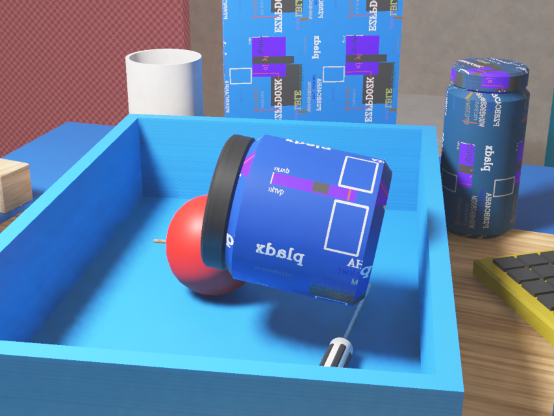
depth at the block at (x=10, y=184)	72 cm
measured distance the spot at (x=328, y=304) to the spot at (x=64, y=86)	227.3 cm
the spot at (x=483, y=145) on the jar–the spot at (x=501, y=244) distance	8.2 cm
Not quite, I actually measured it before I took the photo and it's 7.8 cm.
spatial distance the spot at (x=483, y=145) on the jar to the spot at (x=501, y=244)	7.8 cm
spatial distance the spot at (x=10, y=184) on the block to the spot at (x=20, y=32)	199.5 cm
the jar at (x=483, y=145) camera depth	61.2 cm
